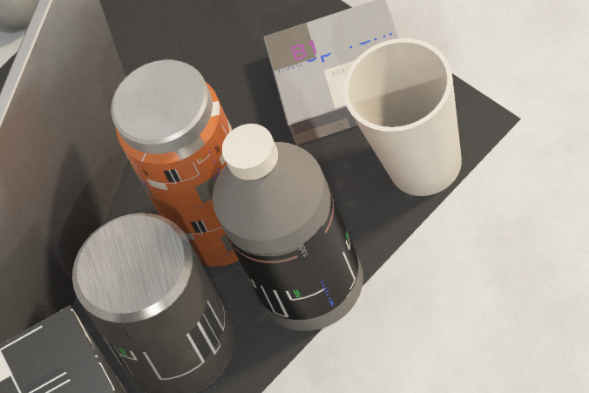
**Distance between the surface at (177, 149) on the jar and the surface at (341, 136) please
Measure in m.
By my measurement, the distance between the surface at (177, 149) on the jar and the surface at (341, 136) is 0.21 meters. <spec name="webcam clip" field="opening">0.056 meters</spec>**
0.21 meters

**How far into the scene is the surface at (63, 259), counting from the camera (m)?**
About 1.77 meters

